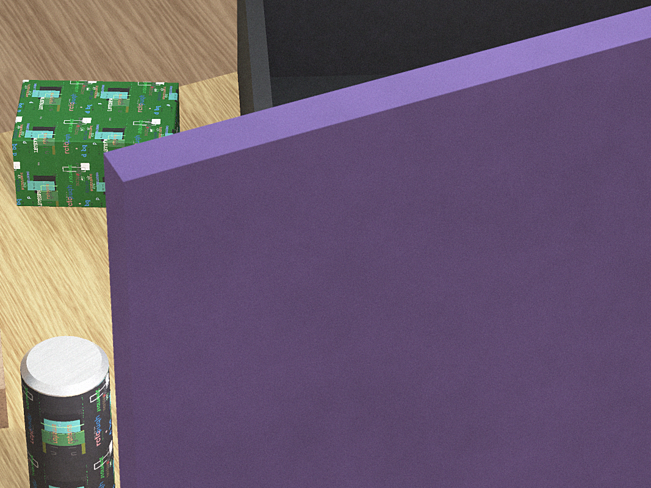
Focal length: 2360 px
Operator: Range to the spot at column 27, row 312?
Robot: Estimated at 165.3cm.
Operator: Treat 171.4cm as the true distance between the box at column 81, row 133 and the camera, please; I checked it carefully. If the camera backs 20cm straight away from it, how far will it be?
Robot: That comes to 191.4cm.
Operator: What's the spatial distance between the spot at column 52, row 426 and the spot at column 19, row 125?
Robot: Straight line: 37cm.
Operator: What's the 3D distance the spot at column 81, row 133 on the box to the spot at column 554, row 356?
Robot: 72.7cm
